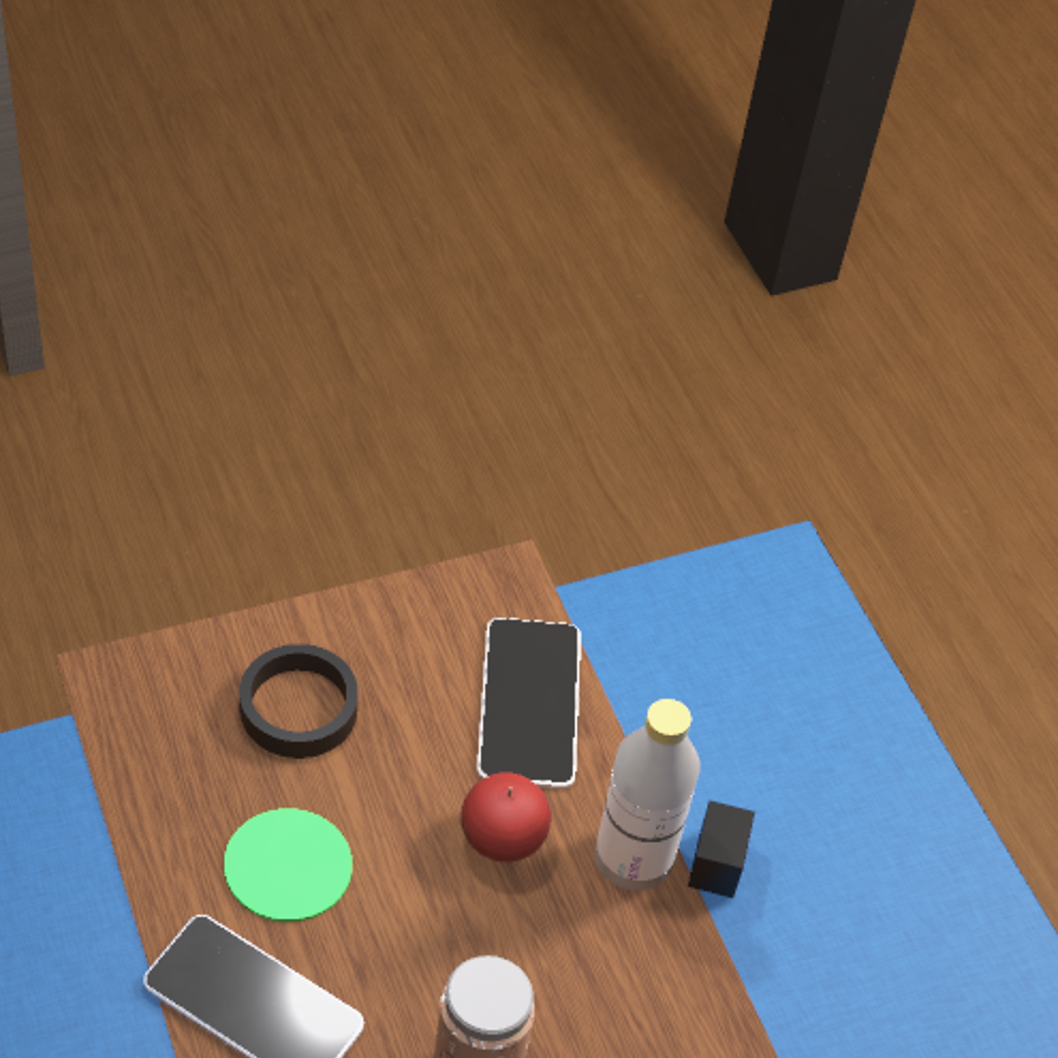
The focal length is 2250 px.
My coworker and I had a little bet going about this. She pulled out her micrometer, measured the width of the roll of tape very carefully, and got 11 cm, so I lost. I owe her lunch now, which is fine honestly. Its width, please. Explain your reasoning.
Actual size = 11.0 cm (from the question)
There's nothing to calculate: the width is 11.0 cm.
